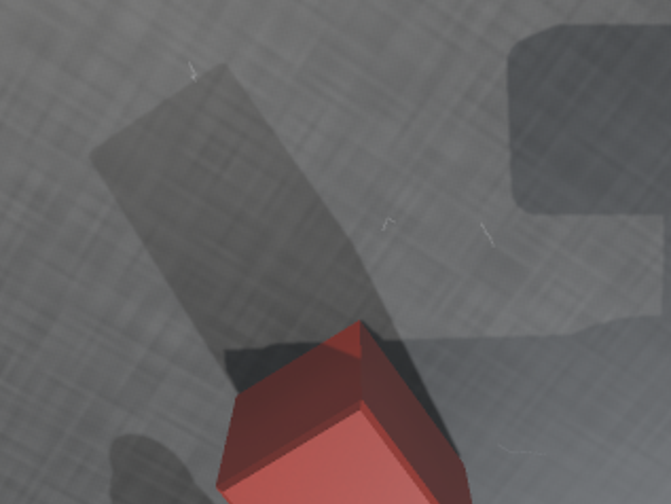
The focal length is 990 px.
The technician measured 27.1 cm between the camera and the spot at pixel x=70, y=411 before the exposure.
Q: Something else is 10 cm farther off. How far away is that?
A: 37.1 cm
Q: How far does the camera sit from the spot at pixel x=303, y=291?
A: 25.8 cm
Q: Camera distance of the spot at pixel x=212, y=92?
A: 24.1 cm
